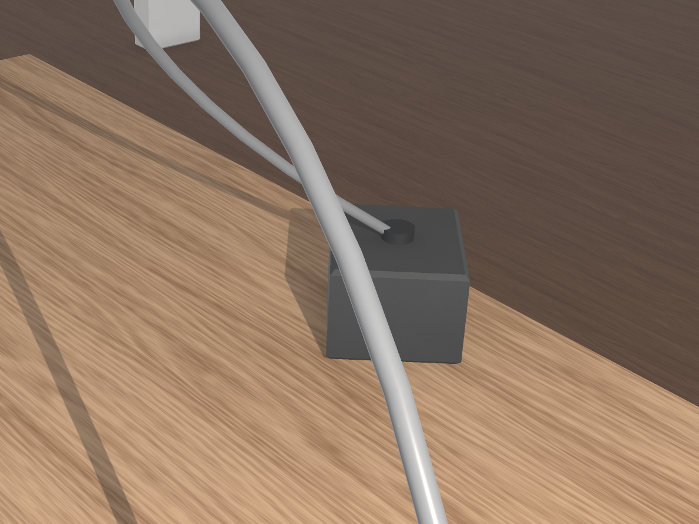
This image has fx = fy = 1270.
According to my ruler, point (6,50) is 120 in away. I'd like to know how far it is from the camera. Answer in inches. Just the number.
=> 120
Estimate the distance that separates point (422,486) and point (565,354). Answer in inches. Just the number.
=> 14
